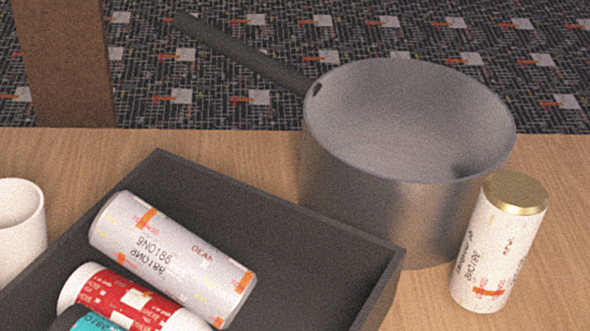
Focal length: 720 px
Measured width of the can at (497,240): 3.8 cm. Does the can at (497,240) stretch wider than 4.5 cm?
No.
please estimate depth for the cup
47.4 cm.
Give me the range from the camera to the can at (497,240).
44 cm.
